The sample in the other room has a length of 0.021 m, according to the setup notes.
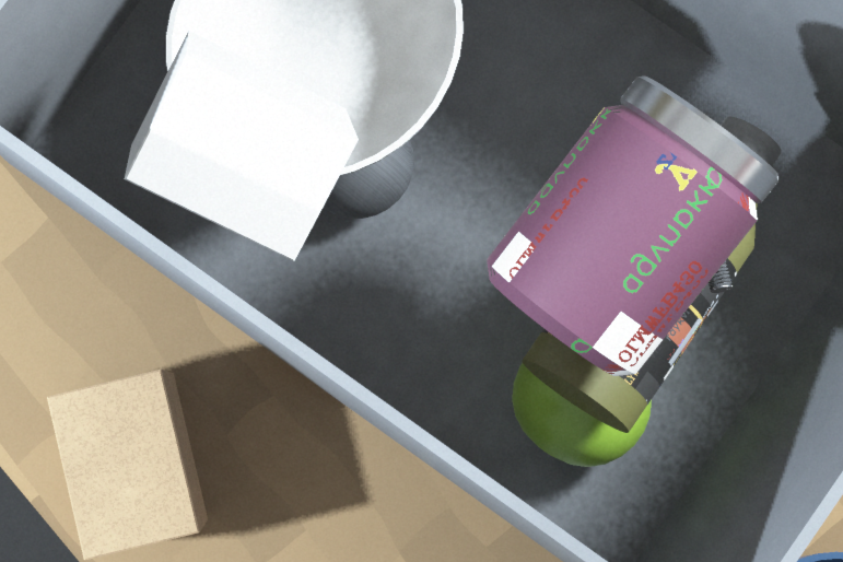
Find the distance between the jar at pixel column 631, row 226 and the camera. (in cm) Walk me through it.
Physical size: about 10.5 cm
Edges: (550, 331), (713, 121)
Size in pixels = sqrt((713 - 550)^2 + (331 - 121)^2) = 266 px
Focal length: about 1810 px
Distance from the camera = focal length * physical size / size in pixels = 1810 * 10.5 / 266 = 71.4 cm
